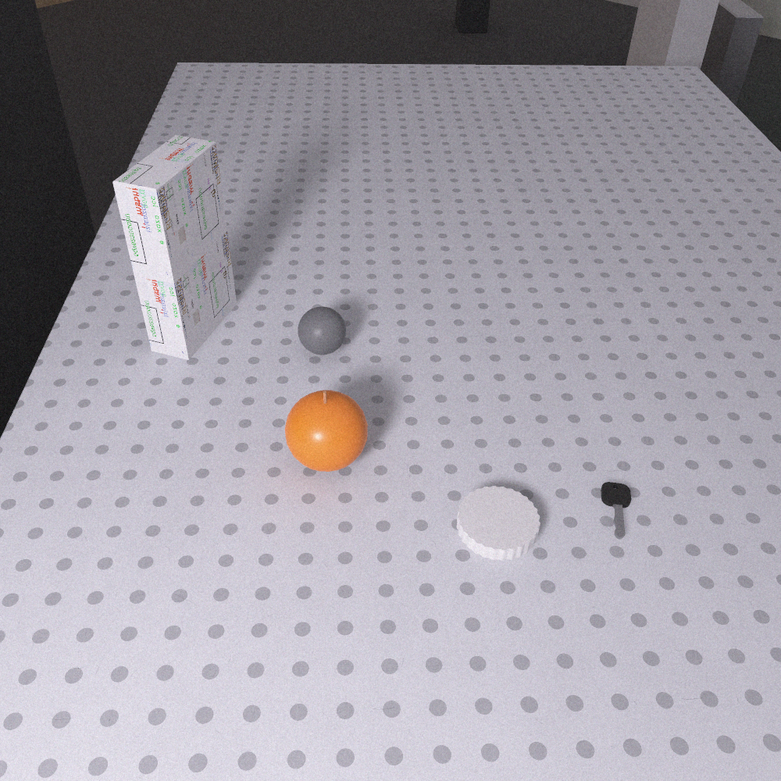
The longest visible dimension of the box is 0.179m.
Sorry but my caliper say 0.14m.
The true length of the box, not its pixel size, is 0.14m.
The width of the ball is 0.032m.
